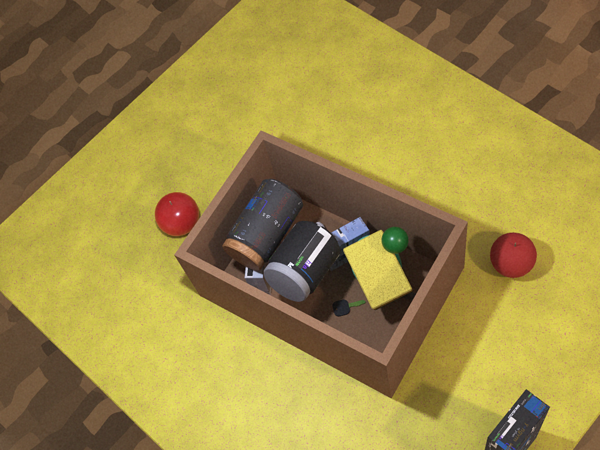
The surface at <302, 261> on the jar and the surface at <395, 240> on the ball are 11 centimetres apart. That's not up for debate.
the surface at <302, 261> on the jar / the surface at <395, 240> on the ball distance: 11 centimetres.
